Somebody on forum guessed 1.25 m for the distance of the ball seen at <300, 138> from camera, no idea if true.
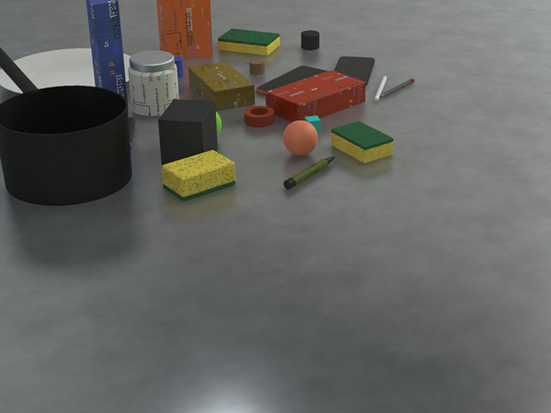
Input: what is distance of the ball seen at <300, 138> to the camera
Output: 1.65 m
